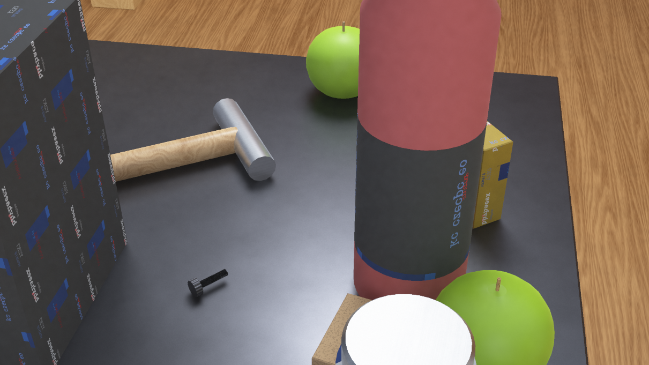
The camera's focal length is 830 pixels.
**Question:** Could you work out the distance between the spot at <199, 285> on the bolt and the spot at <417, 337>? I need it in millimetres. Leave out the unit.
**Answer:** 269

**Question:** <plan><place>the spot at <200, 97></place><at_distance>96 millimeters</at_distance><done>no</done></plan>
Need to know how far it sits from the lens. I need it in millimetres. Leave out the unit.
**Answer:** 885

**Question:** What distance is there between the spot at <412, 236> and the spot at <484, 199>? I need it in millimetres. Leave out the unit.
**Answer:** 140

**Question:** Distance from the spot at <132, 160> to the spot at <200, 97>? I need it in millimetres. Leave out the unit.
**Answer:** 155

